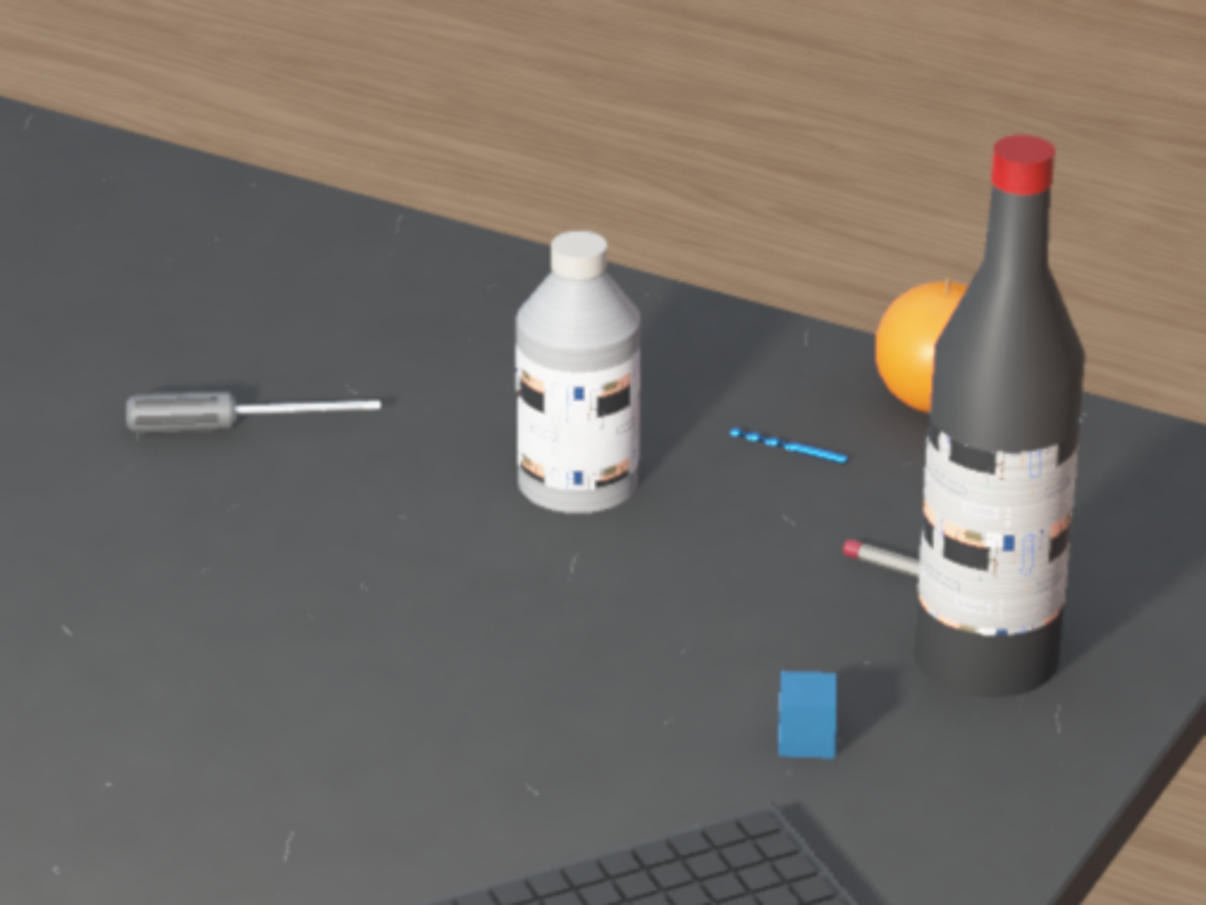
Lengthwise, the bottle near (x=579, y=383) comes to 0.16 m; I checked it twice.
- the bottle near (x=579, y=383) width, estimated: 0.07 m
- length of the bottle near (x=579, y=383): 0.16 m
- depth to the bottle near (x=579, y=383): 2.16 m
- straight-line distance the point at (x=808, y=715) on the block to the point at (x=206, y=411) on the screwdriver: 0.45 m
